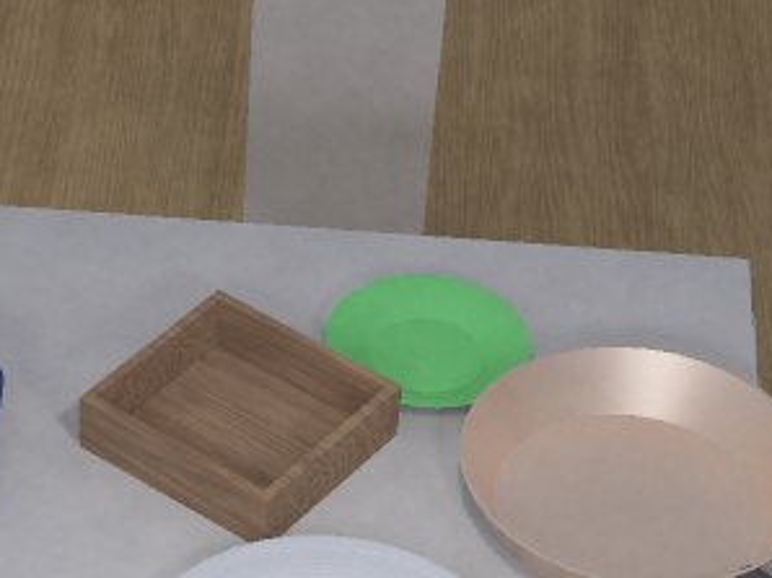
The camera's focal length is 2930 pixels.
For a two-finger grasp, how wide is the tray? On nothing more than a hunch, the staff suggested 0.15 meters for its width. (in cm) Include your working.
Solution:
Depth ~ 200.5 cm
Endpoints: (134, 356), (346, 476)
Apparent size = sqrt((346 - 134)**2 + (476 - 356)**2) = 244 px
Real size = depth * apparent size / focal length = 200.5 * 244 / 2930 = 16.7 cm
